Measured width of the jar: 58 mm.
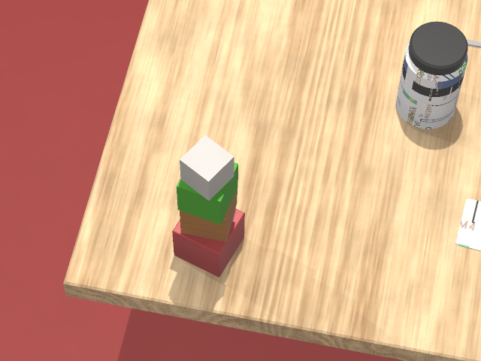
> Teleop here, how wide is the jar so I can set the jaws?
58 mm
